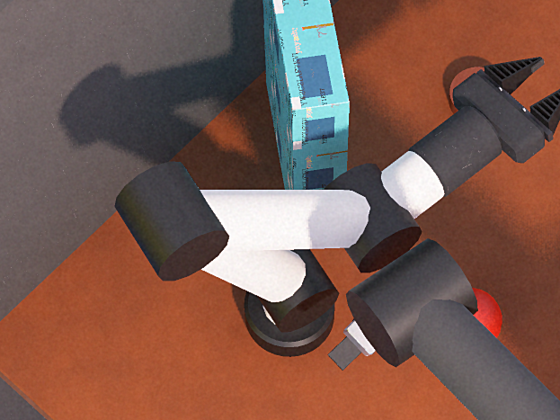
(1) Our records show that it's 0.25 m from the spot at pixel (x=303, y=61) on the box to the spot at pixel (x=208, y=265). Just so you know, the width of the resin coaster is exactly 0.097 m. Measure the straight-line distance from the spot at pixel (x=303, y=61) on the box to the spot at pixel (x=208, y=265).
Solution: 0.25 m
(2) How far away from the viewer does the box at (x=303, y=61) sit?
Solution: 2.16 m
